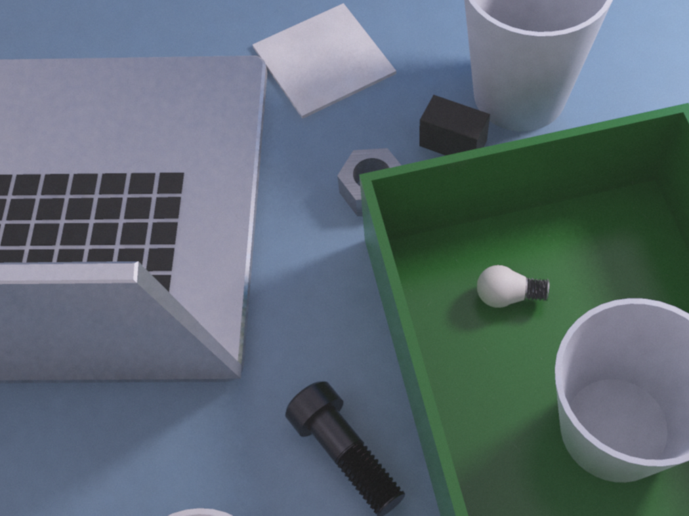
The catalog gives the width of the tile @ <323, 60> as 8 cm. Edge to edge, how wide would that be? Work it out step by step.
Physical size = 8.0 cm (given)
There's nothing to calculate: the width is 8.0 cm.
